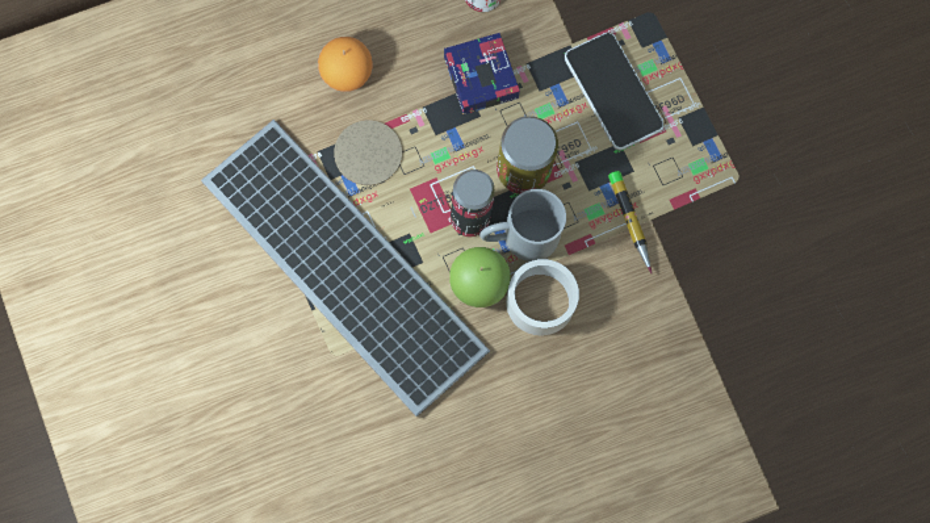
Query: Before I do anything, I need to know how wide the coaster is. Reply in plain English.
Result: Width-wise, the coaster comes in at 9 cm.
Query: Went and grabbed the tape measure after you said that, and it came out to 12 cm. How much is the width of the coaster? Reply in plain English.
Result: The width across the coaster works out to 12 cm.
